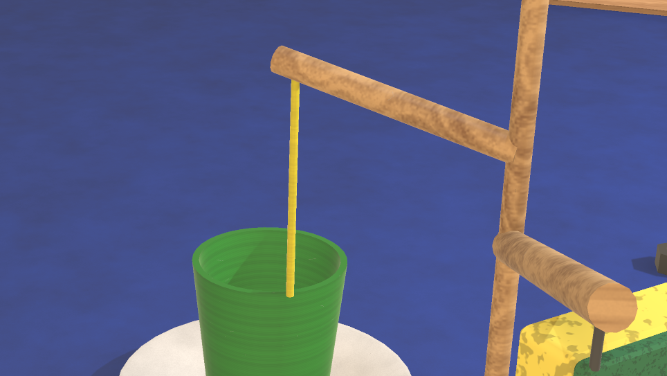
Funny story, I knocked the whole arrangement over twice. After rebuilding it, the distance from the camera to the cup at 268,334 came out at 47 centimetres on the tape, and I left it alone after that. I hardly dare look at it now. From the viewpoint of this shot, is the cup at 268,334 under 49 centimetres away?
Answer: yes
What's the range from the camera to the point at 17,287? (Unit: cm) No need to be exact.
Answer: In camera coordinates, the point at 17,287 has a depth of 85 centimetres.
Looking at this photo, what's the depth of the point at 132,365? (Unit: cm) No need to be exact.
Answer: Measured from the camera, the point at 132,365 is 72 centimetres away.
